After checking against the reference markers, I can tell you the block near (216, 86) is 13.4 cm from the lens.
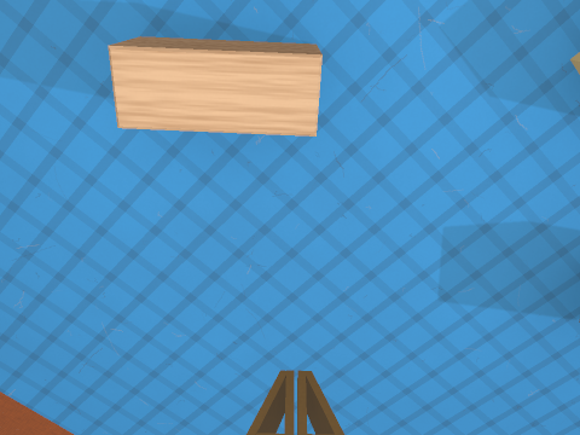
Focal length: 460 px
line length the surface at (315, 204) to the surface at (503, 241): 8.1 cm
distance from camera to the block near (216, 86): 13.4 cm
